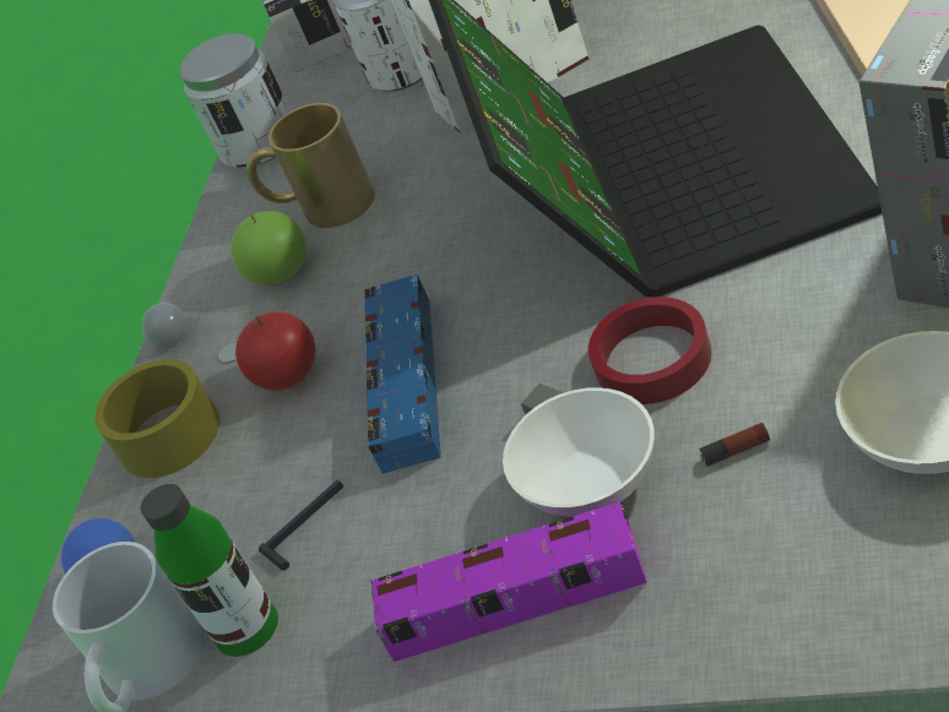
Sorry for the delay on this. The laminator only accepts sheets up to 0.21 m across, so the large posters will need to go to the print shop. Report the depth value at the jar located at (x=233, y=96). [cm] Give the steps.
Physical size: about 8.5 cm
Edge pixels: (198, 118), (275, 79)
Apparent size = sqrt((275 - 198)^2 + (118 - 79)^2) = 86 px
Focal length: about 1550 px
Distance = focal length * physical size / apparent size = 1550 * 8.5 / 86 = 153.2 cm
